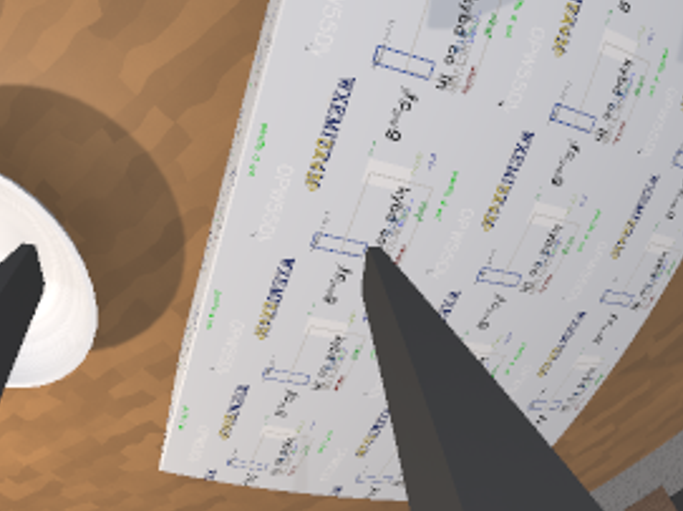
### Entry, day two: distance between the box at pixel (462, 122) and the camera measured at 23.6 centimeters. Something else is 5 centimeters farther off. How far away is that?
28.6 centimeters.

